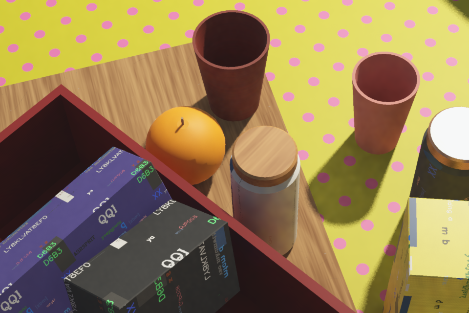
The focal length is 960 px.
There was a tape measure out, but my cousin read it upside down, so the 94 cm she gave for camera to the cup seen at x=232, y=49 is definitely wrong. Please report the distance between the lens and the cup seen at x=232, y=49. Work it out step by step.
Actual size ≈ 11.8 cm
Opposite edges: (217, 116), (236, 10)
Apparent size = sqrt((236 - 217)^2 + (116 - 10)^2) = 108 px
Distance from the camera = focal length * actual size / apparent size = 960 * 11.8 / 108 = 104.9 cm
